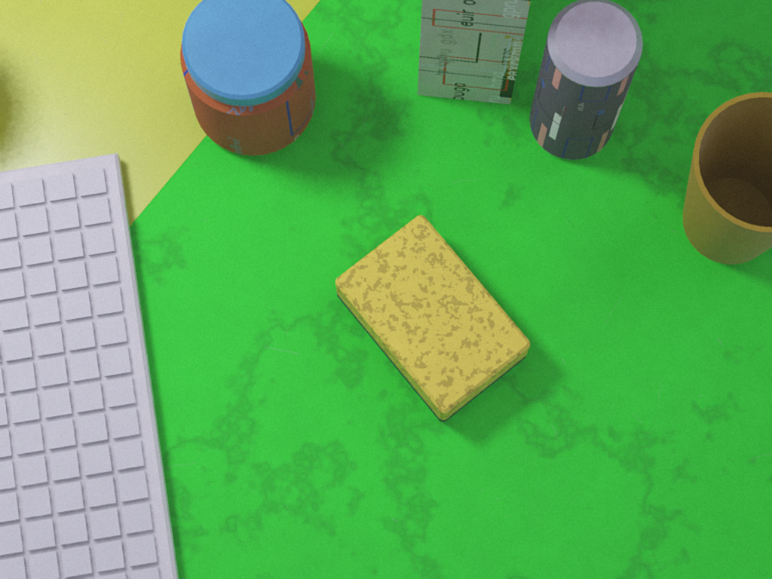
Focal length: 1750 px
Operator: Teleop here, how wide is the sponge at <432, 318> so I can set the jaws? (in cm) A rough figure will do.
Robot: 7 centimetres
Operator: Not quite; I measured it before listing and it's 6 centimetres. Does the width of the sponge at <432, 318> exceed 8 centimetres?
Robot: nope
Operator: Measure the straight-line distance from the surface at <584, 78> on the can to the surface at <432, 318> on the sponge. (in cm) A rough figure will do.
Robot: 15 centimetres
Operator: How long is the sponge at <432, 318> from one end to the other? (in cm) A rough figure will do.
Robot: 9 centimetres
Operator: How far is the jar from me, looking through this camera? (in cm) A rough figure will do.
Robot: 86 centimetres
